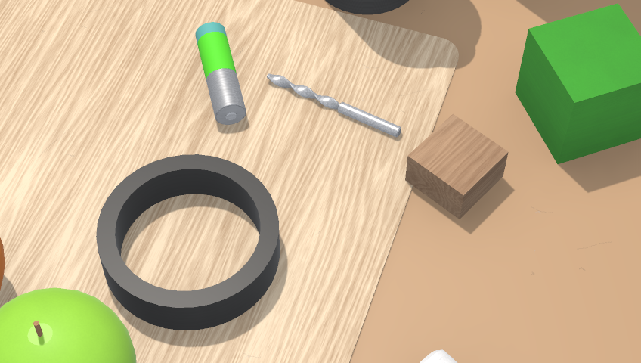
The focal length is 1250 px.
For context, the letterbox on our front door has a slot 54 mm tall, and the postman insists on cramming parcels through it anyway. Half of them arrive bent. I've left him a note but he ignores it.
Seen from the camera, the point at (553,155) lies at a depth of 711 mm.
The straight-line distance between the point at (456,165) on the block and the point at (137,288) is 184 mm.
